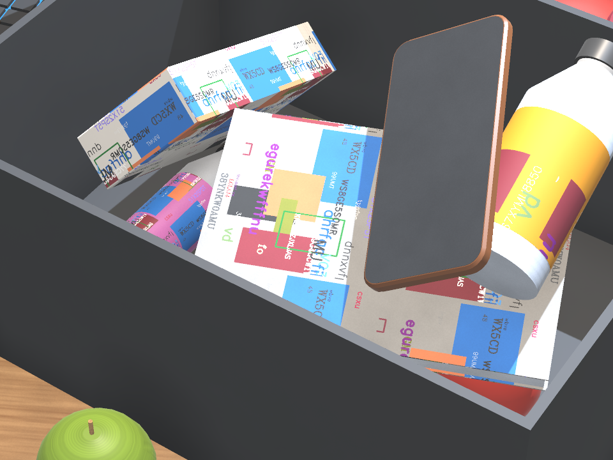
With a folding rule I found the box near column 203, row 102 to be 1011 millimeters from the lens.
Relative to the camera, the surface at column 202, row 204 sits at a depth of 1092 millimeters.
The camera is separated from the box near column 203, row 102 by 1011 millimeters.
